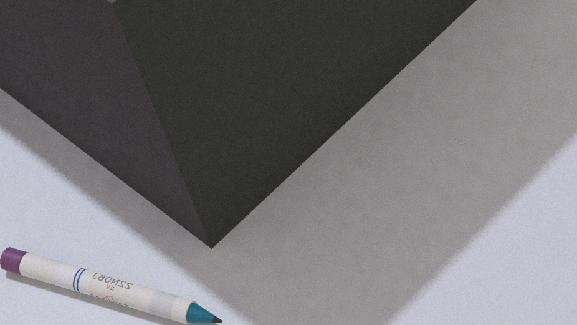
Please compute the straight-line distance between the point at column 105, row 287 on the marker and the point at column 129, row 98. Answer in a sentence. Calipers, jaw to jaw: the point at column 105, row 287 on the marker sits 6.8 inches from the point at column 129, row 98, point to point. In the real scene, the point at column 105, row 287 on the marker and the point at column 129, row 98 are separated by 6.8 inches, point to point.
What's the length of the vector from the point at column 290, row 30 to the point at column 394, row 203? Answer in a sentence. The direct distance between the point at column 290, row 30 and the point at column 394, row 203 works out to 6.6 inches.
